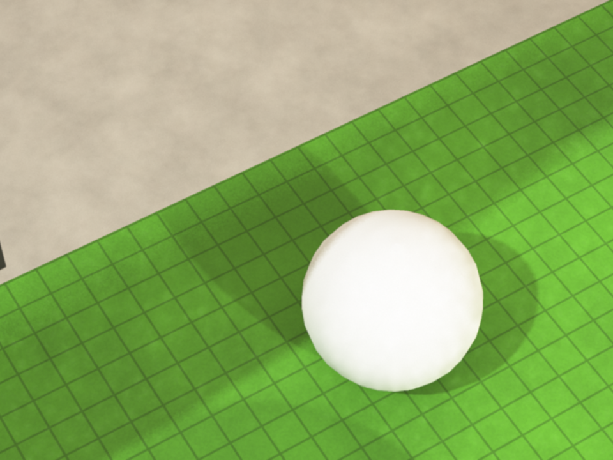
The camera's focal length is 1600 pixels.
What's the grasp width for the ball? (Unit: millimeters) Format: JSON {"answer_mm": 46}
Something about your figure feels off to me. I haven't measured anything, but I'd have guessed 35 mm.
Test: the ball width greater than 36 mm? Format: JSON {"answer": true}
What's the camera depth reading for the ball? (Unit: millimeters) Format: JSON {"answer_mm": 397}
